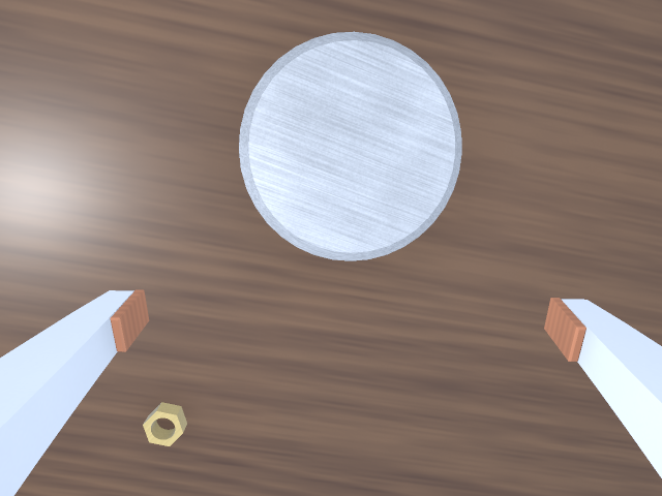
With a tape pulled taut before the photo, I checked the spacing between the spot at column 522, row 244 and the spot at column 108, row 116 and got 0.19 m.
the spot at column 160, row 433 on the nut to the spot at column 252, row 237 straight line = 0.1 m
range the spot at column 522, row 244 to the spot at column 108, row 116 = 0.19 m
